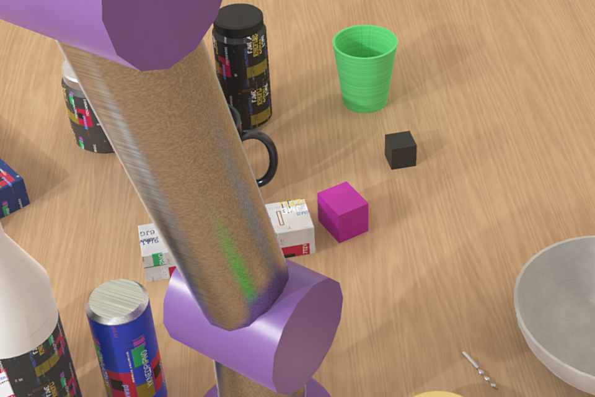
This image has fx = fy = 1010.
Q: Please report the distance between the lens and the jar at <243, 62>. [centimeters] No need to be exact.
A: about 117 cm
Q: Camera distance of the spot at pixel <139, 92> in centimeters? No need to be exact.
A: about 53 cm
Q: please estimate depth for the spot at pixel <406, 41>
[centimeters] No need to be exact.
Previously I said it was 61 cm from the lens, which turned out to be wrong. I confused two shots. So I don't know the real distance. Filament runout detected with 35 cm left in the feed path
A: about 139 cm
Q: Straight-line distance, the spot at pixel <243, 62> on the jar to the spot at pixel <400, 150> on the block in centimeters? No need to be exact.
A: about 21 cm
